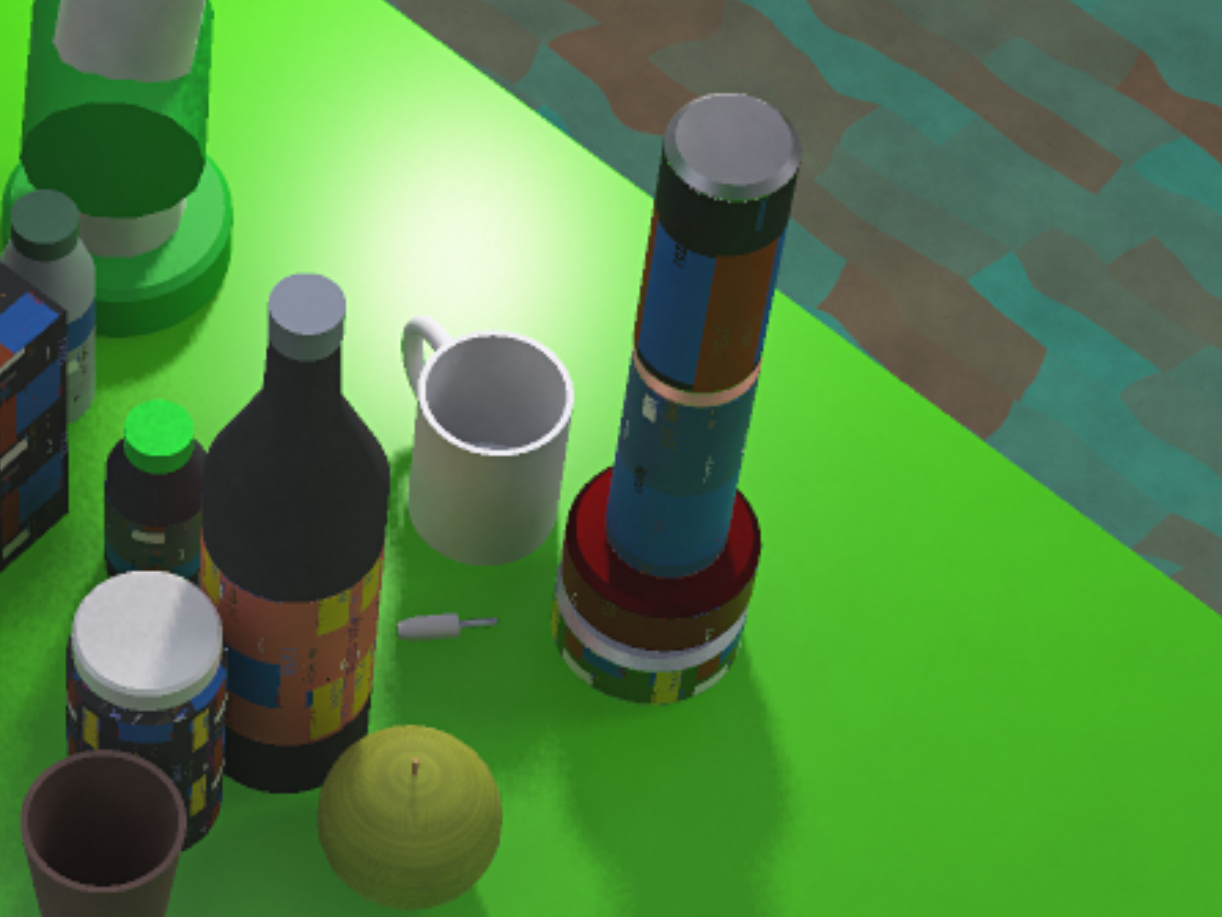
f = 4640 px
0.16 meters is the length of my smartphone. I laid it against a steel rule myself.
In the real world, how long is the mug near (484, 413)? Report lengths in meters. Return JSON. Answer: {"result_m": 0.1}
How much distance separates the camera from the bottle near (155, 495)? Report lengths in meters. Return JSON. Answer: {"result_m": 2}
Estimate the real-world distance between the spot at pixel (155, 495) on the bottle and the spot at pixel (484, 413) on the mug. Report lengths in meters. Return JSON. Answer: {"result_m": 0.18}
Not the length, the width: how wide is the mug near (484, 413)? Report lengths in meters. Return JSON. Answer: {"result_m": 0.07}
